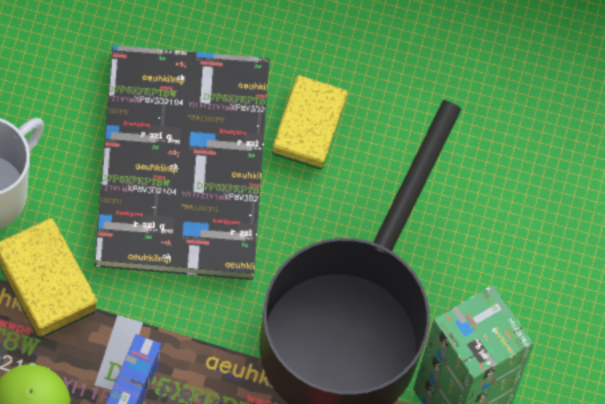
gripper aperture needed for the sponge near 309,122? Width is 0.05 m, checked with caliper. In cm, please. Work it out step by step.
Actual size ≈ 5.0 cm, as given
So the width is 5.0 cm.
